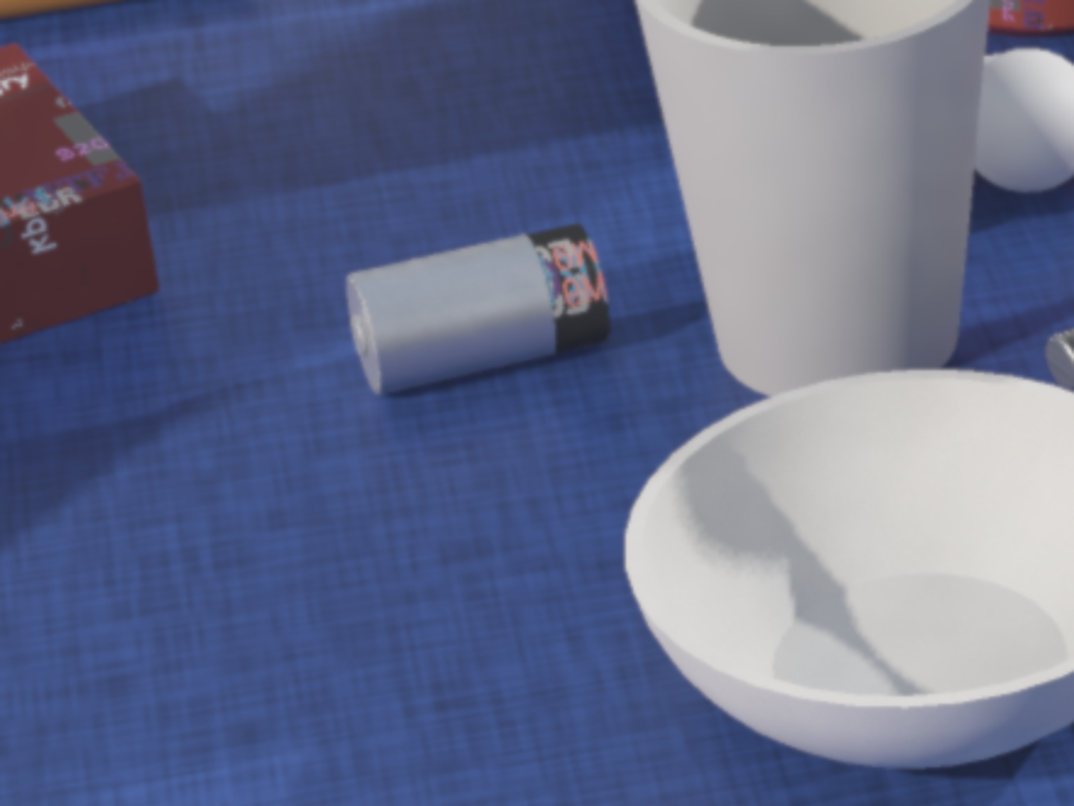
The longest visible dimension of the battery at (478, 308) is 53 mm.
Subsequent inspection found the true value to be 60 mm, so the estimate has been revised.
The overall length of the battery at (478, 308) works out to 60 mm.
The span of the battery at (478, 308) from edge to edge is 28 mm.
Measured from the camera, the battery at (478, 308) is 999 mm away.
